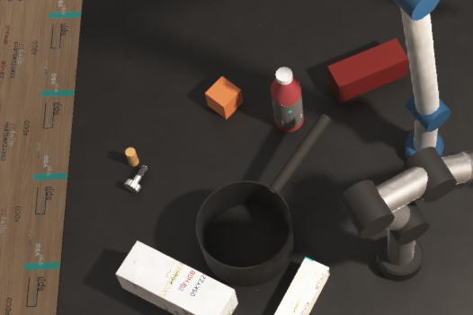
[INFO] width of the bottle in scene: 0.05 m.
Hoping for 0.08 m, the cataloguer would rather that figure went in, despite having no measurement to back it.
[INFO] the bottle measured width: 0.05 m.
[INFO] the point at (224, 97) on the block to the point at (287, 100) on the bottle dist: 0.15 m.
